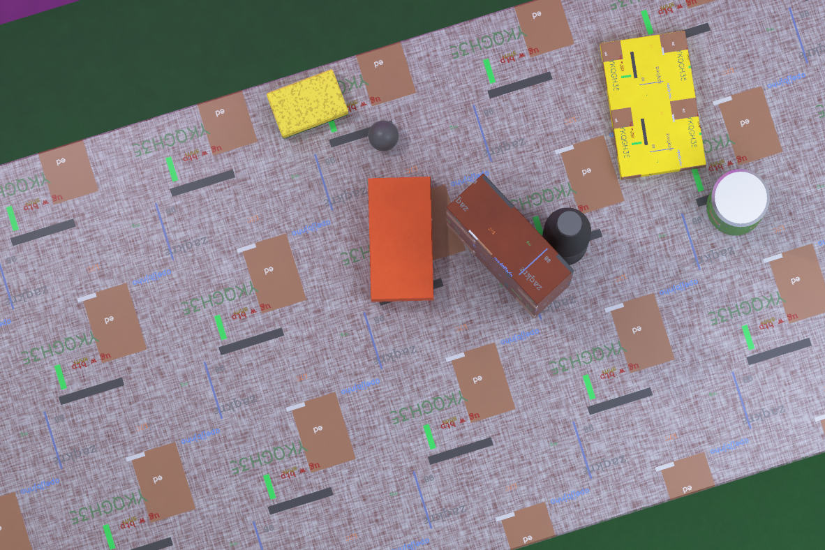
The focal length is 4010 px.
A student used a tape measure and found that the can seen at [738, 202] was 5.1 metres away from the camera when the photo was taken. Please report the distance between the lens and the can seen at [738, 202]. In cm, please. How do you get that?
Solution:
Depth = 510.0 cm (your figure)
No estimate is needed, so the answer is 510.0 cm.
